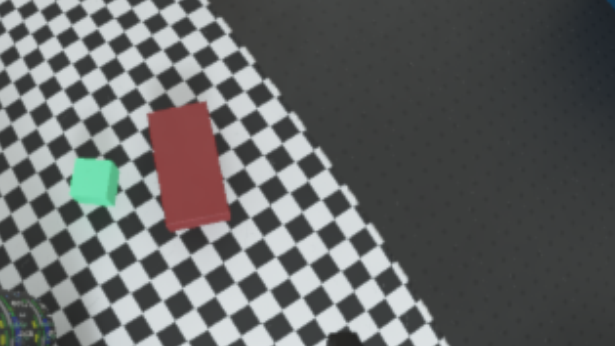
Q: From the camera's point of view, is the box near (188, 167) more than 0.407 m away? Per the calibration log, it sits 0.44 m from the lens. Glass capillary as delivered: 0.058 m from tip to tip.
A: Yes
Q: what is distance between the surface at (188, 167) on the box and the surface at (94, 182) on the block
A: 0.083 m
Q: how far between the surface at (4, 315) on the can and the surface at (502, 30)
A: 1.732 m
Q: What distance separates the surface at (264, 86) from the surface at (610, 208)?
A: 1.504 m
